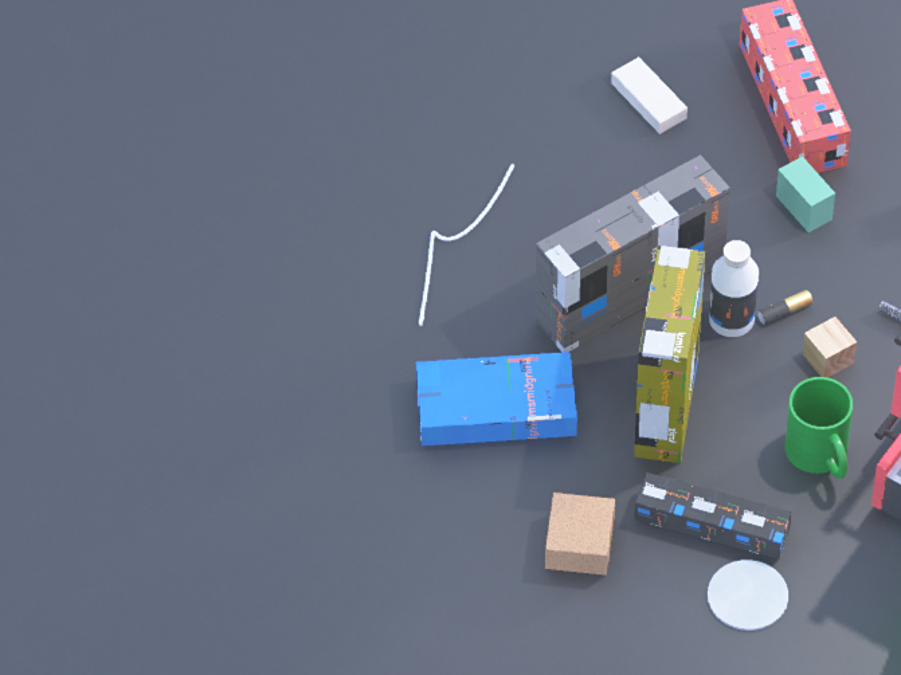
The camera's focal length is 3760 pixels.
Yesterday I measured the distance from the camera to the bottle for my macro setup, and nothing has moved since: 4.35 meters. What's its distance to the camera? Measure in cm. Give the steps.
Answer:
Distance = 435.0 cm (from the question)
No estimate is needed, so the answer is 435.0 cm.
